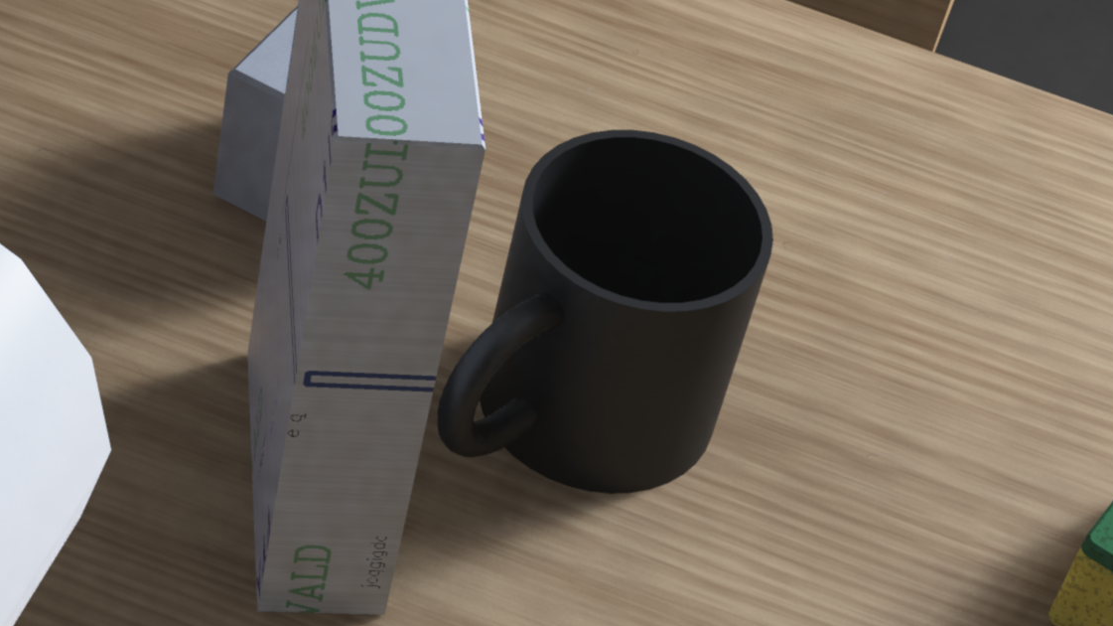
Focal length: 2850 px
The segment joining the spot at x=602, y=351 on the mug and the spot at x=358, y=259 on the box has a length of 12 centimeters.
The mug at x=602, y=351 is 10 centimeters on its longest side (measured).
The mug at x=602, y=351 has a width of 7 centimeters.
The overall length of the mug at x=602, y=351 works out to 10 centimeters.
